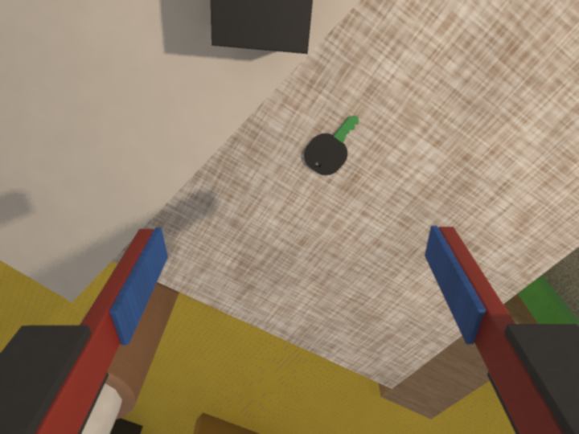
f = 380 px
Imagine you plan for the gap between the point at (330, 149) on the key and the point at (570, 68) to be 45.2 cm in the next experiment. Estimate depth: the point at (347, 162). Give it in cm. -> 26.4 cm
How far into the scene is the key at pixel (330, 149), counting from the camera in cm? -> 25.5 cm
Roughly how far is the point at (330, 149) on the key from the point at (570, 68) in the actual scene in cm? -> 14.8 cm
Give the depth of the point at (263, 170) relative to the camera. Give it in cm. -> 26.9 cm
